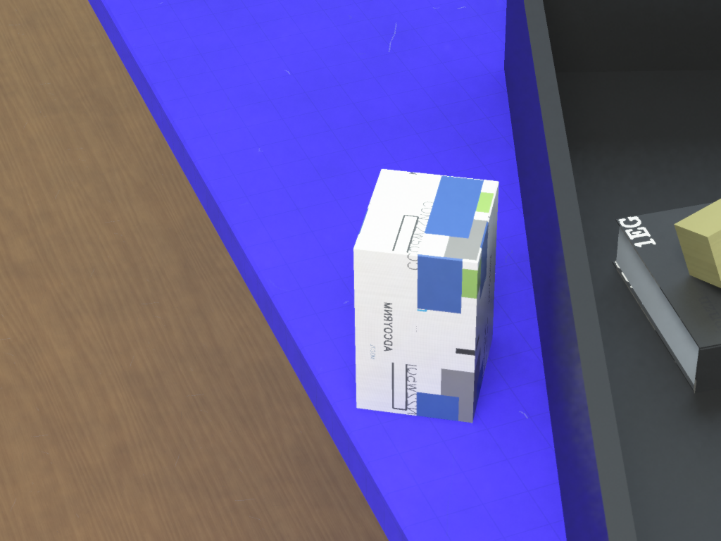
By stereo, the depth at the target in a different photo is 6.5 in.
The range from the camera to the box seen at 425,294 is 38 in.
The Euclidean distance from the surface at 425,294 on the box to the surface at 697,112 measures 14.6 in.
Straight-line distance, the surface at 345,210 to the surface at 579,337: 12.7 in.
